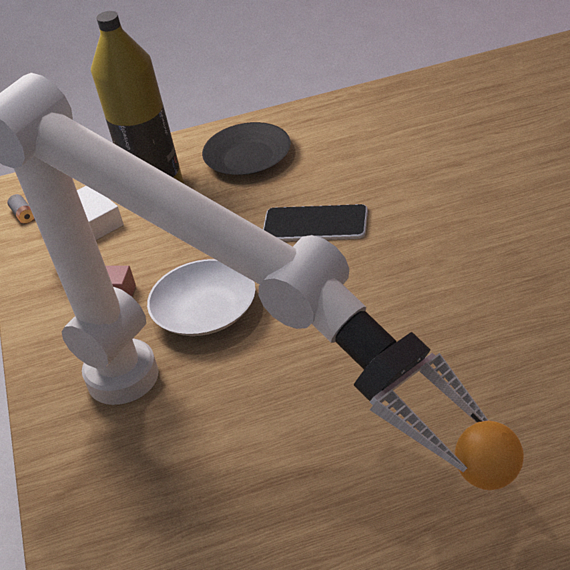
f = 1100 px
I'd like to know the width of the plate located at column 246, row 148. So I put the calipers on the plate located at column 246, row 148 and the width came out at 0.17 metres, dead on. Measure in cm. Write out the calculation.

Actual span ≈ 17.0 cm, as given
Answer: 17.0 cm
